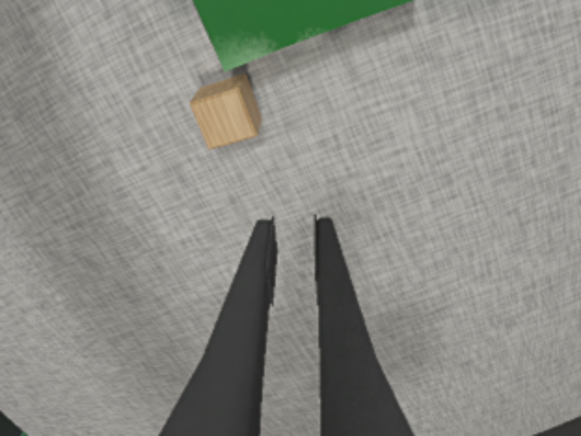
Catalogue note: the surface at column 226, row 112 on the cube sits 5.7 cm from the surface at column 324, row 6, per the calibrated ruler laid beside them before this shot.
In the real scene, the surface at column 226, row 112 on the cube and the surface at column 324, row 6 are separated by 5.7 cm, point to point.
